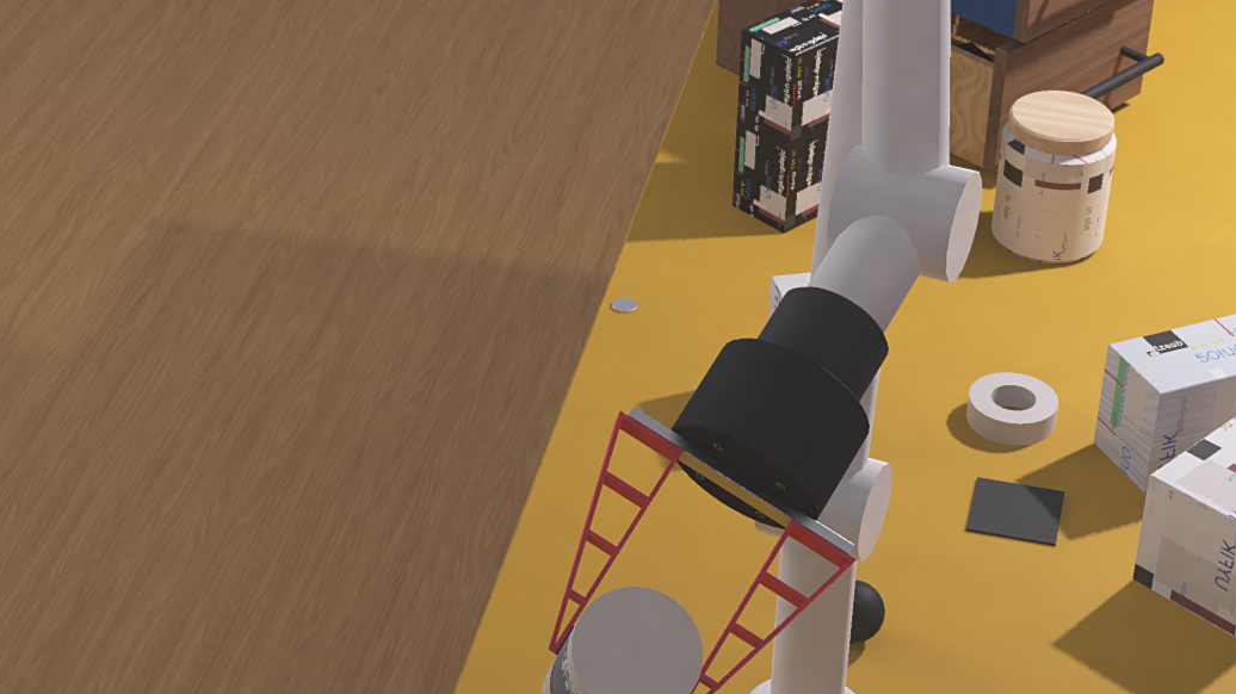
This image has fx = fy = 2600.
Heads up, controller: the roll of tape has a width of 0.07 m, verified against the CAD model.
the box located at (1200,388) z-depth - 1.97 m
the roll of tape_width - 0.07 m
